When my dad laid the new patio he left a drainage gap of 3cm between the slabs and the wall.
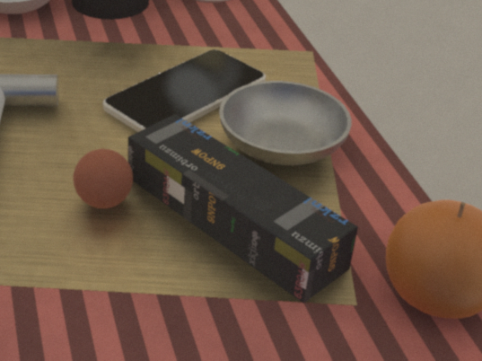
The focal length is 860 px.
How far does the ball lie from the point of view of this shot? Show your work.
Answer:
True span ≈ 4.1 cm
Edge pixels: (74, 178), (132, 178)
Span in the image = 132 - 74 = 58 px
Distance = focal length * true span / span in the image = 860 * 4.1 / 58 = 60.8 cm
